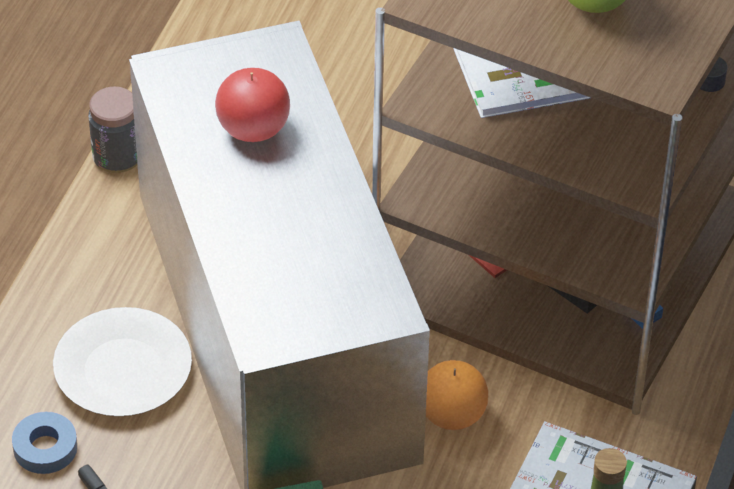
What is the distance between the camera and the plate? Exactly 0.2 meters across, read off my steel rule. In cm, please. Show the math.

True span = 20.0 cm, as given
Edges: (54, 361), (190, 361)
Apparent span = 190 - 54 = 136 px
Focal length ~ 2690 px
Depth = focal length * true span / apparent span = 2690 * 20.0 / 136 = 395.6 cm
